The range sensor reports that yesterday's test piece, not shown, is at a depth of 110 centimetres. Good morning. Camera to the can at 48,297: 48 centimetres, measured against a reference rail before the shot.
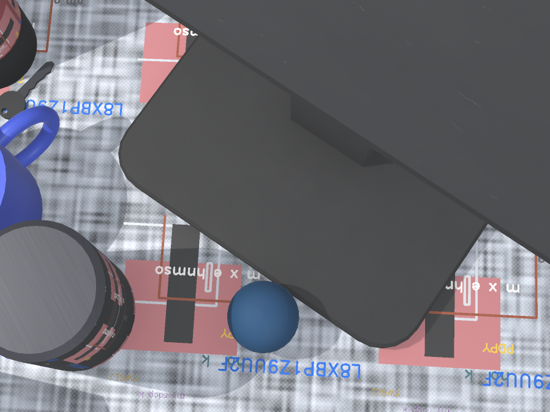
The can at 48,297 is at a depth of 48 centimetres.
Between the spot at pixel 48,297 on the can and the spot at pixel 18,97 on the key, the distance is 18 centimetres.
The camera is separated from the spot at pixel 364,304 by 57.4 centimetres.
